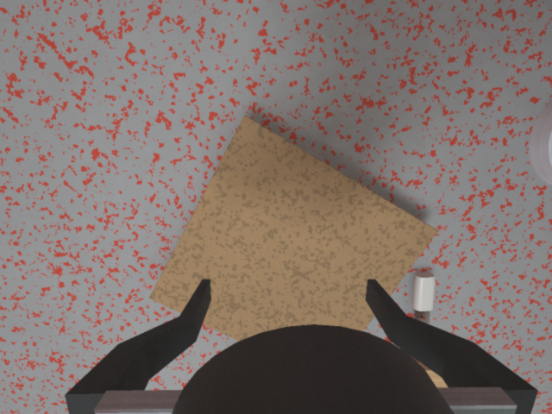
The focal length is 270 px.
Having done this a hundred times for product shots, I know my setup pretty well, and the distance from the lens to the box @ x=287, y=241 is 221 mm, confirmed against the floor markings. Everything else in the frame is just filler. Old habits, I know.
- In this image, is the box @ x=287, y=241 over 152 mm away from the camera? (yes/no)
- Yes.
